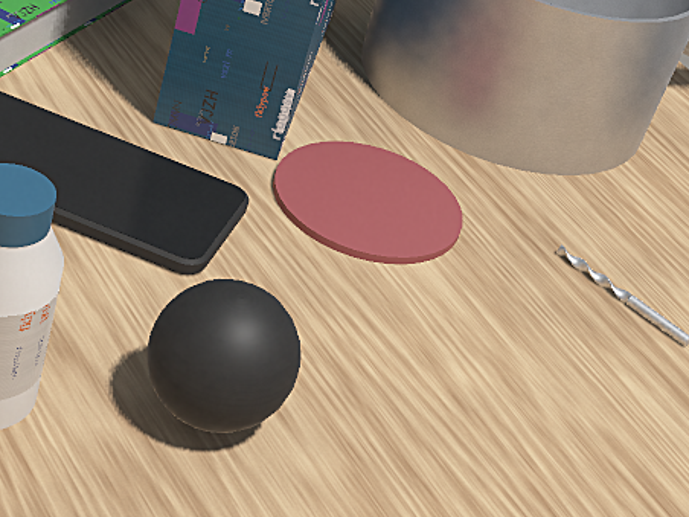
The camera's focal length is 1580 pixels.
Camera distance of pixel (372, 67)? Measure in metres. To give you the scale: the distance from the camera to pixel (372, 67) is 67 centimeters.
0.67 m.
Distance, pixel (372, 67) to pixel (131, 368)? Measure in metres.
0.225 m.
